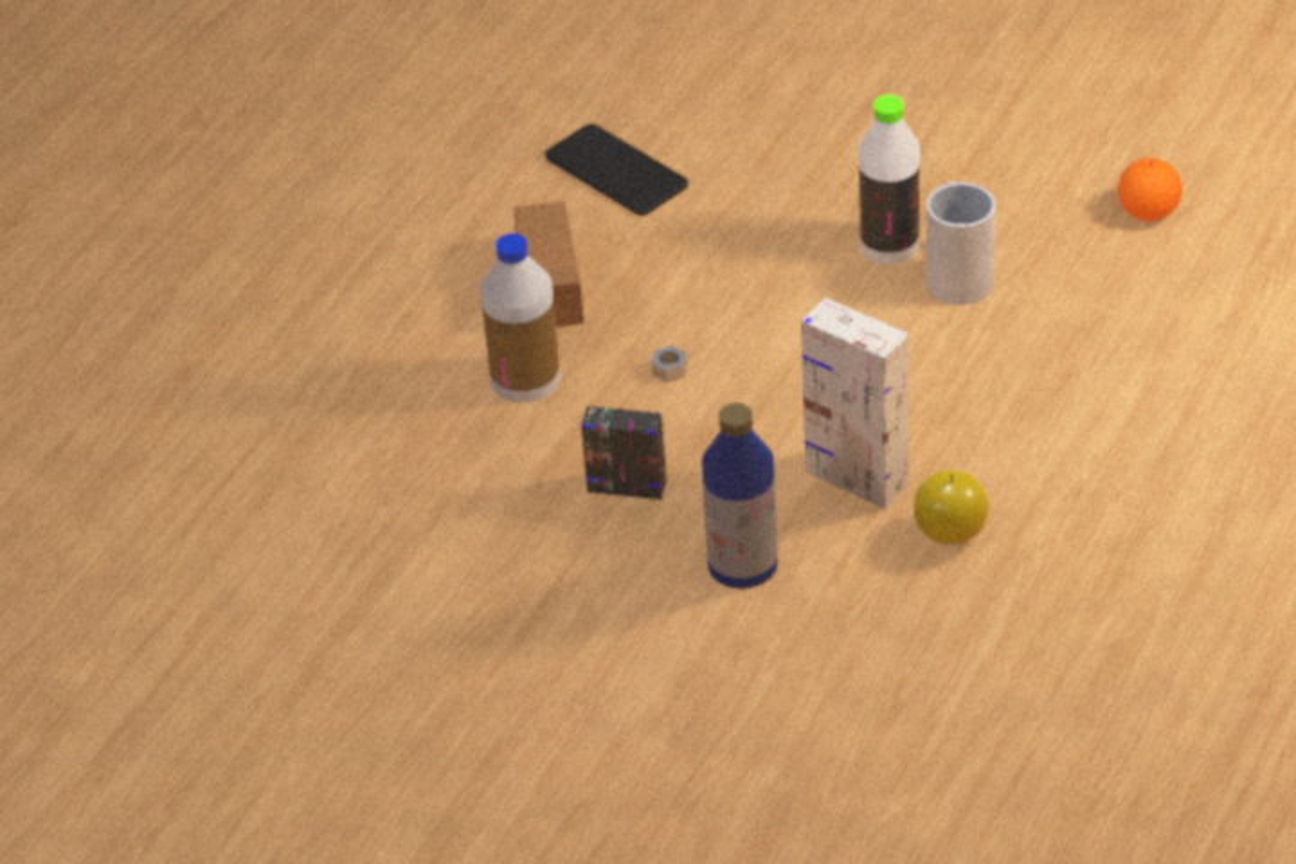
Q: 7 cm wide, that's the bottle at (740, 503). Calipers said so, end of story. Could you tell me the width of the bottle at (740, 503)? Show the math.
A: Real size = 7.0 cm, as given
There's nothing to calculate: the width is 7.0 cm.
